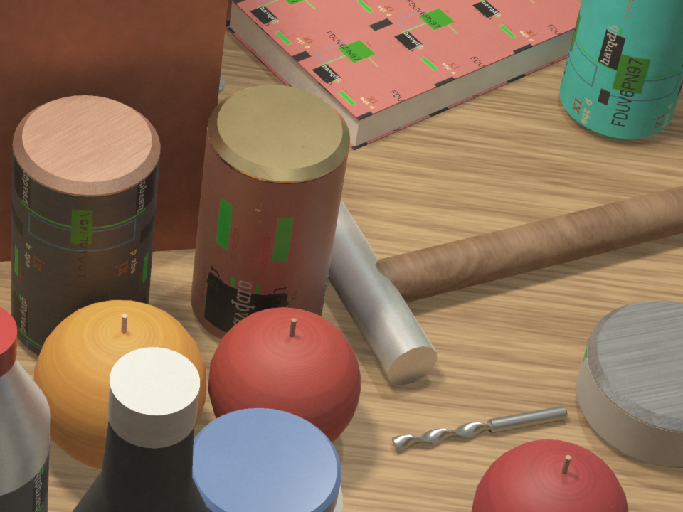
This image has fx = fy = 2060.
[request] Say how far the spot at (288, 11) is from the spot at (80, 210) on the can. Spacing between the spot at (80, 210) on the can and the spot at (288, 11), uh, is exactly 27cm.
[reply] It comes to 27cm.
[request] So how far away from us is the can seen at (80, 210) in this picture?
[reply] 83.9cm from the camera.
